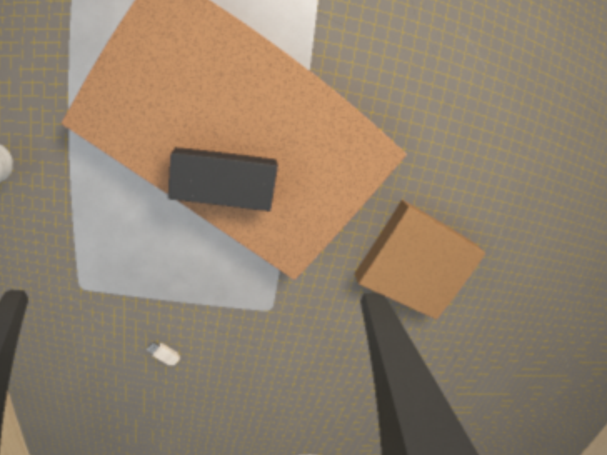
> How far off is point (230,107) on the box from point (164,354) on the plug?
Approximately 280 mm.
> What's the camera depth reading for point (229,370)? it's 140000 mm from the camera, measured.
Roughly 448 mm. The 140000 mm figure must have the wrong number or unit.
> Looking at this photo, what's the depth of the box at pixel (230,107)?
Approximately 305 mm.
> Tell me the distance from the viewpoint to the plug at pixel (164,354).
Approximately 420 mm.
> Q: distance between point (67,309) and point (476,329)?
Approximately 482 mm.
